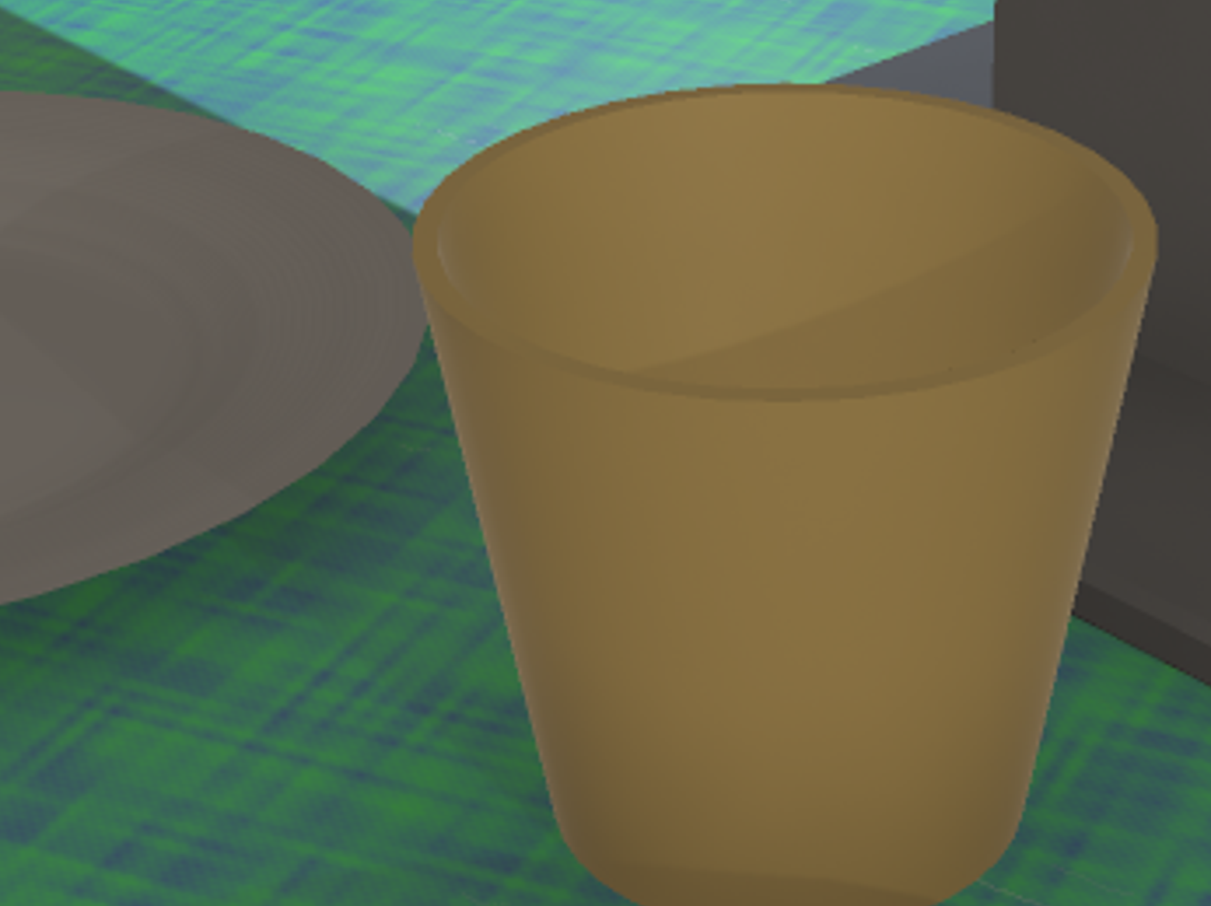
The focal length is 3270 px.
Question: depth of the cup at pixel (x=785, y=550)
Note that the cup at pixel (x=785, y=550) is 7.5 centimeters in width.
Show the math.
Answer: Physical size = 7.5 cm (your figure)
Endpoints: (457, 423), (1079, 573)
Apparent size = √((1079 − 457)² + (573 − 423)²) = 640 px
Distance = focal length × physical size ÷ apparent size = 3270 × 7.5 ÷ 640 = 38.3 cm
